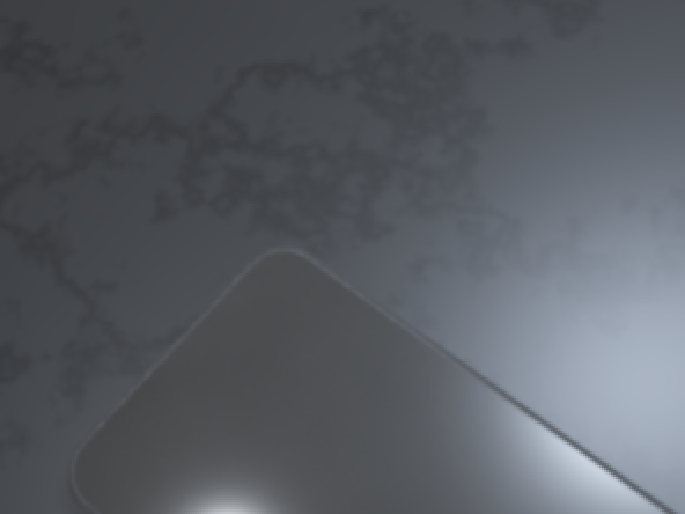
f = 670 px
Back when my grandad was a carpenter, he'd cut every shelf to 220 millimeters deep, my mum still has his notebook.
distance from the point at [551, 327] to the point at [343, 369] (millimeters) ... 50
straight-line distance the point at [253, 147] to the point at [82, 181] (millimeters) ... 46
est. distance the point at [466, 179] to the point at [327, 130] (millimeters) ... 40
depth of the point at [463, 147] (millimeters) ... 179
